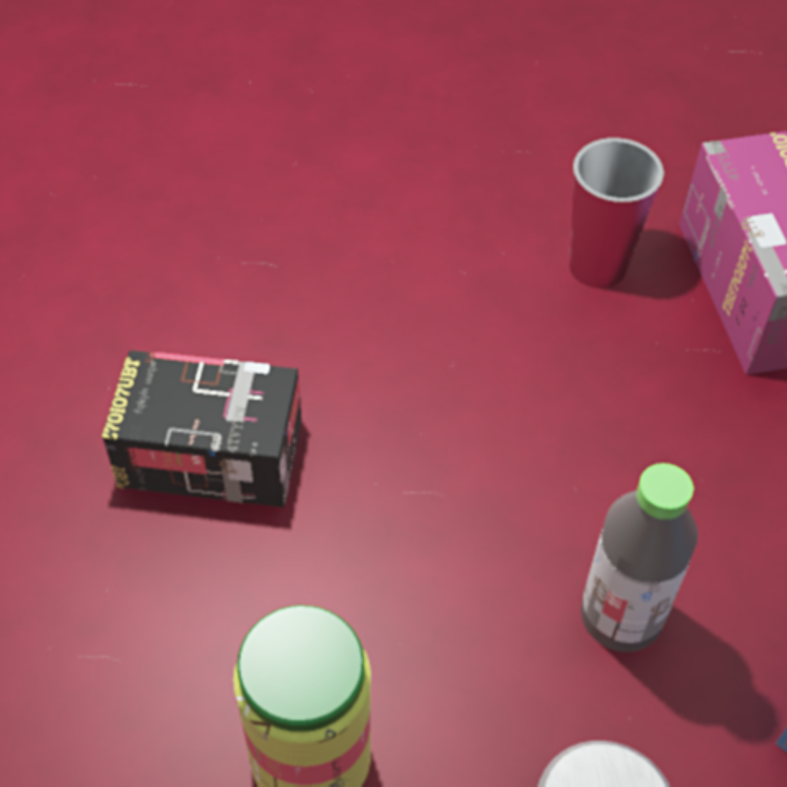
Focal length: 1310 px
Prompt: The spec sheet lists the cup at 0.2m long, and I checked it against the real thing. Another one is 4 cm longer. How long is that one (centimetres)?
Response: Going by the figure you gave, it's 24 cm.

